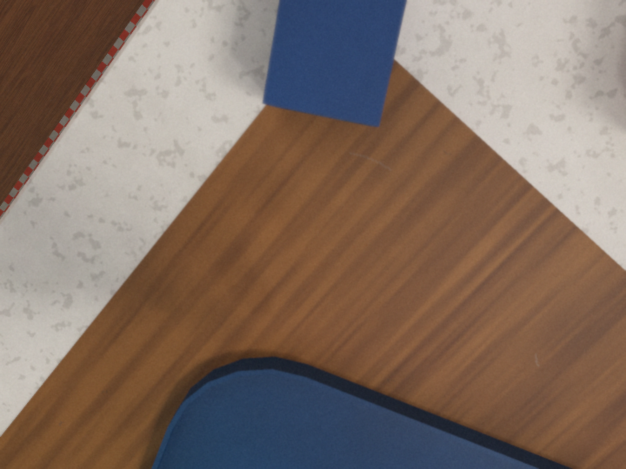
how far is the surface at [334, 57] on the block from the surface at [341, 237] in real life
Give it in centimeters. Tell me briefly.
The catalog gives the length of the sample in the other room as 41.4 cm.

7 cm or so.

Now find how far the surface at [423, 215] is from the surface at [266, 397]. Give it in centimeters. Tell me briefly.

Close to 9.4 cm.

